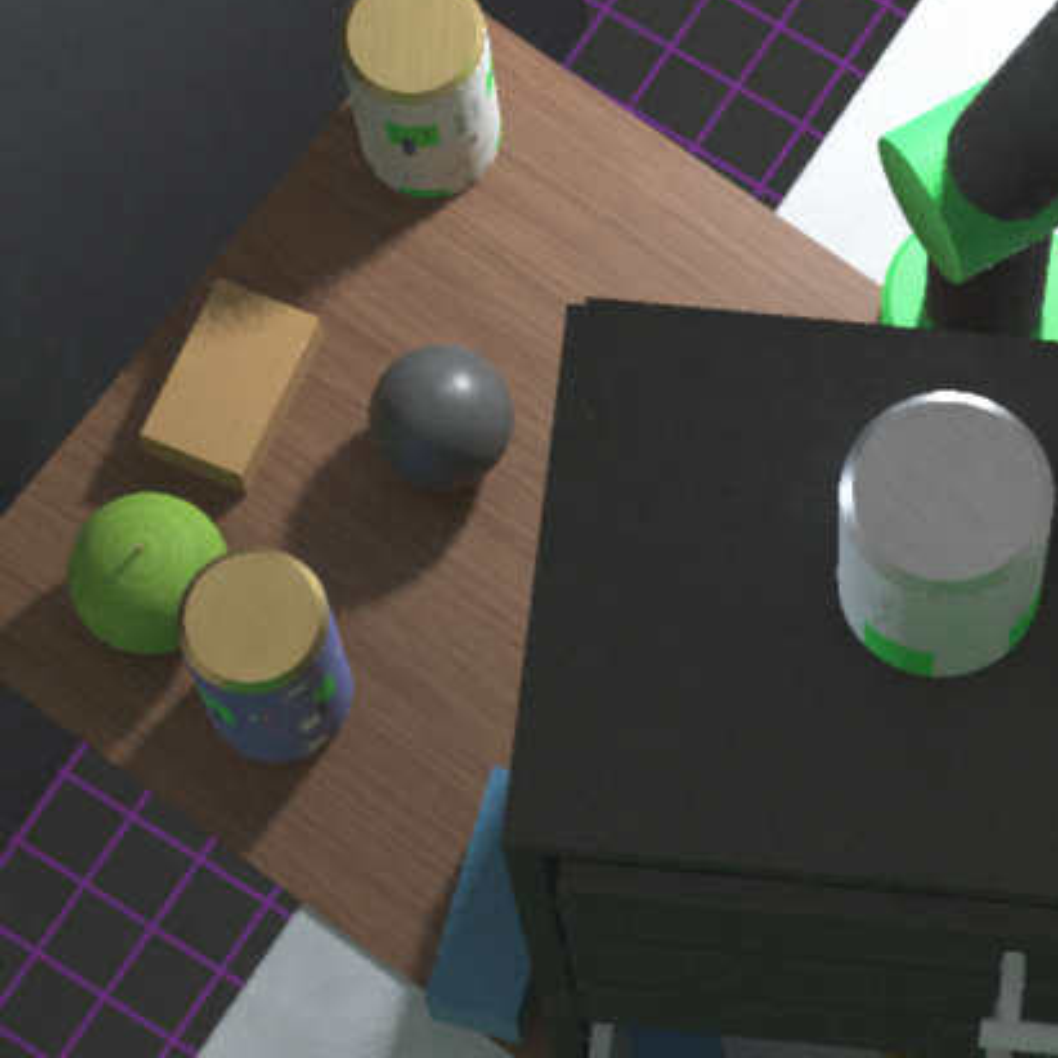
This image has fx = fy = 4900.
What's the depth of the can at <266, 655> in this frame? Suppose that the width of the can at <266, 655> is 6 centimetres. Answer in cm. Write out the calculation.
Real size = 6.0 cm (your figure)
Opposite edges: (194, 678), (336, 631)
Size in the image = √((336 - 194)² + (678 - 631)²) = 150 px
Depth = focal length · real size / size in the image = 4900 · 6.0 / 150 = 196.0 cm
